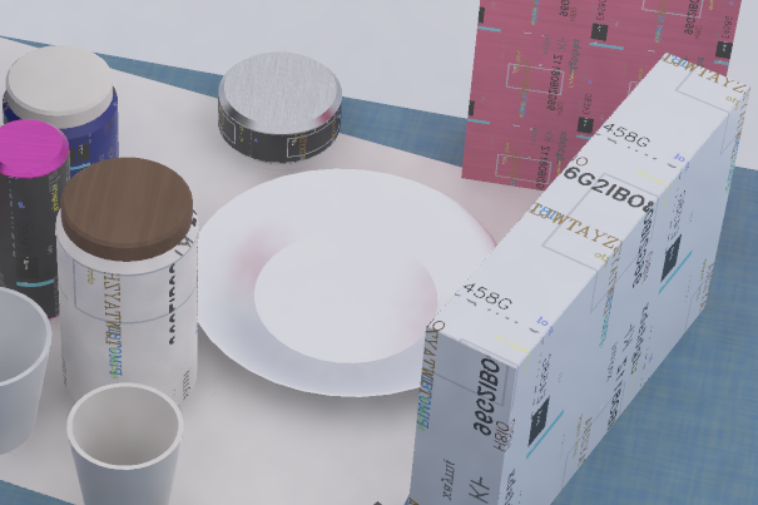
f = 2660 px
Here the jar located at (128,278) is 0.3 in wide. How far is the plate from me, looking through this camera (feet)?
around 5.7 ft
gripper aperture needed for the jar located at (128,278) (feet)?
Roughly 0.3 ft. The 0.3 in figure must have the wrong number or unit.
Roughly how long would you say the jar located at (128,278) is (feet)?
around 0.5 ft
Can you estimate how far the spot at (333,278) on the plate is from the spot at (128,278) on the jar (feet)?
around 0.7 ft
